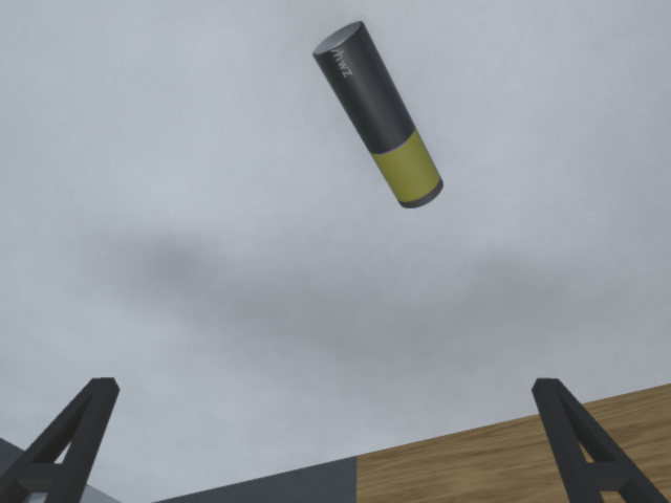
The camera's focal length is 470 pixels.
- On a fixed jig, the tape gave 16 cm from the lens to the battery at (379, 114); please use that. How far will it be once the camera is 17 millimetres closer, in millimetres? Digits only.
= 143
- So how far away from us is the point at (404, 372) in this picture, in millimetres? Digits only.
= 283
